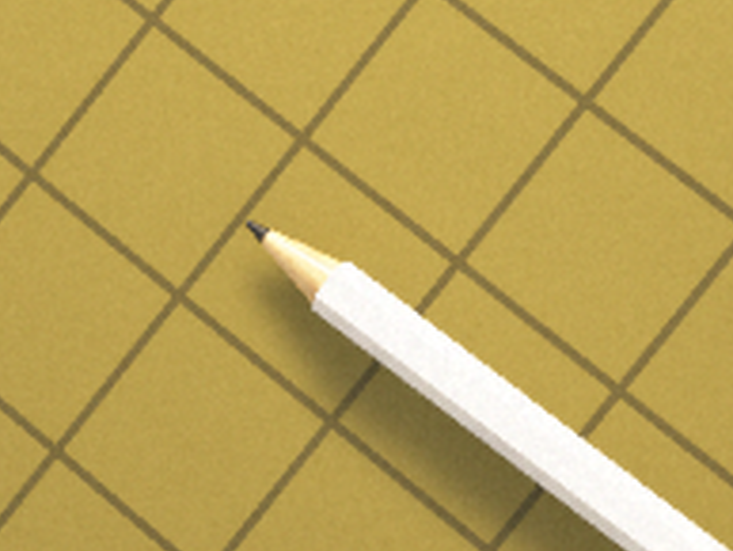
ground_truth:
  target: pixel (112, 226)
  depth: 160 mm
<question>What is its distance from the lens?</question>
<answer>160 mm</answer>
